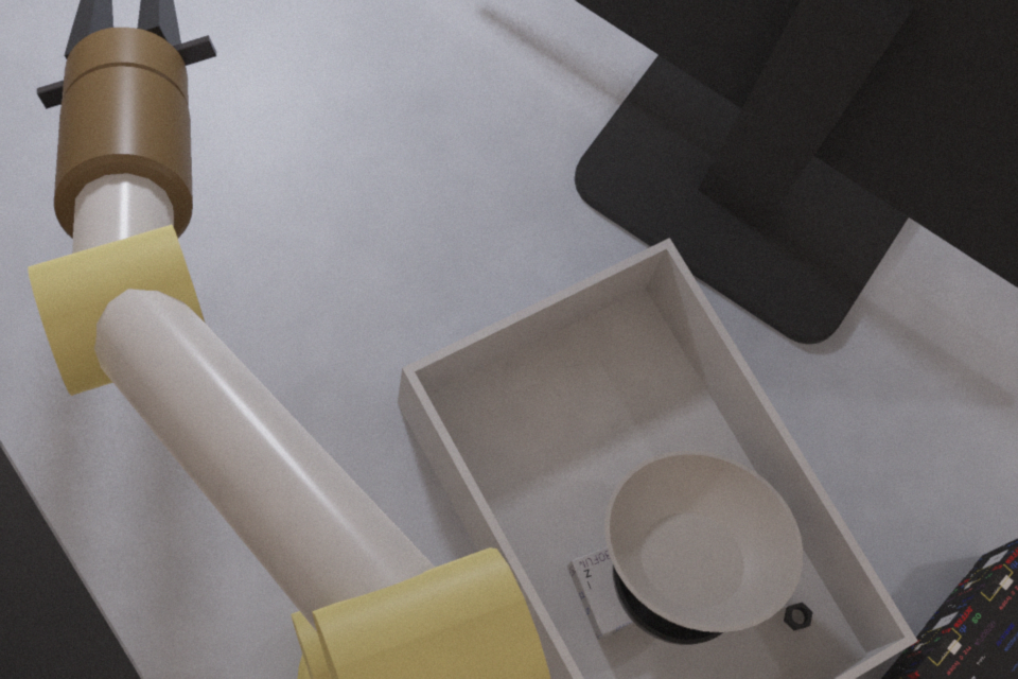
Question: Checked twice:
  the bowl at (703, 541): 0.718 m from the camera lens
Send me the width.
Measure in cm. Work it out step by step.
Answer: Depth = 71.8 cm (your figure)
Edges: (632, 470), (774, 612)
Apparent size = sqrt((774 - 632)^2 + (612 - 470)^2) = 201 px
Focal length ≈ 1490 px
Real size = depth * apparent size / focal length = 71.8 * 201 / 1490 = 9.7 cm
